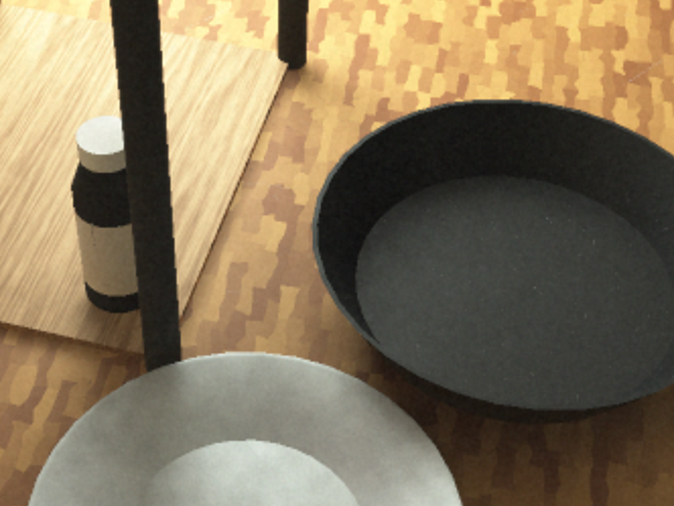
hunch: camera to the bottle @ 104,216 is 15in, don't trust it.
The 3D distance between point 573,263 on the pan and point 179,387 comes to 9.9in.
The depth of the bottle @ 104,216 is 26.6in.
